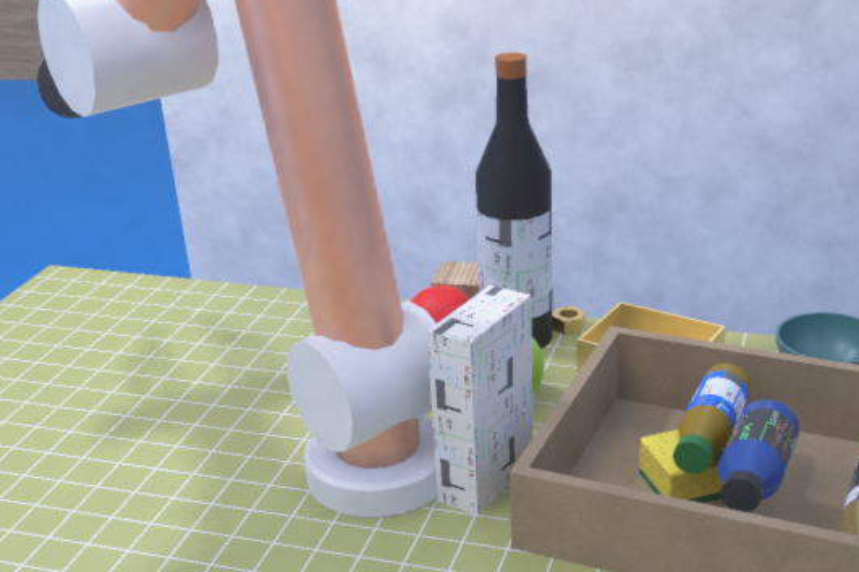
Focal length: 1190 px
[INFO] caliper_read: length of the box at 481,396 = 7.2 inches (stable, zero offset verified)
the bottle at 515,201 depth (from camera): 45.8 inches
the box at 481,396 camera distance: 37.8 inches
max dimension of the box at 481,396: 7.2 inches
